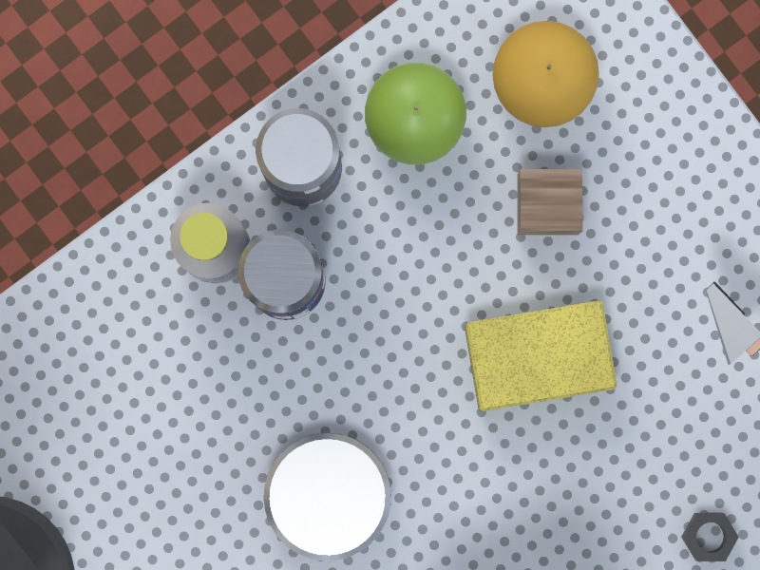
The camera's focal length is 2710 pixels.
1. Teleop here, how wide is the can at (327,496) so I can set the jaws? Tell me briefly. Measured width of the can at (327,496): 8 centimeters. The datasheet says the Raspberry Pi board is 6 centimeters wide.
According to the information above, 8 centimeters.
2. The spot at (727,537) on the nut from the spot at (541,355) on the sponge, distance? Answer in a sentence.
I get 17 centimeters.
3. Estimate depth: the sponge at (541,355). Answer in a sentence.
The depth is 172 centimeters.
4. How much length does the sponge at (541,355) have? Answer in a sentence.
It's 9 centimeters long.
